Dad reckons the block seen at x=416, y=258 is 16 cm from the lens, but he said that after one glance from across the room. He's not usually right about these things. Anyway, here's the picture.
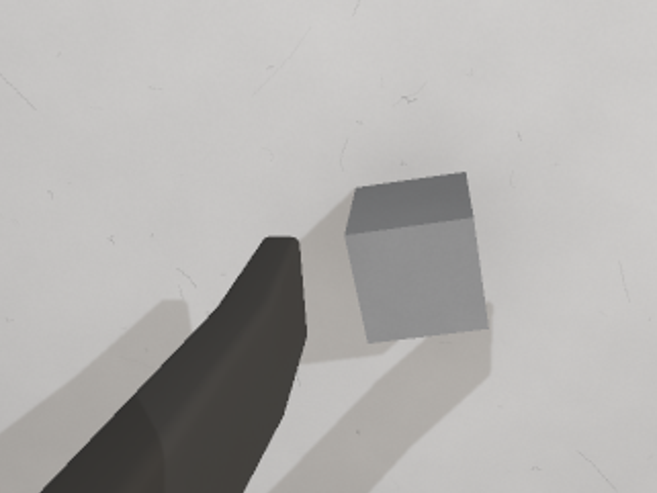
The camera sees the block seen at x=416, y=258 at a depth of 14 cm.
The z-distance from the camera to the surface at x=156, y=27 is 15 cm.
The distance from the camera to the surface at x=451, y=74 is 14 cm.
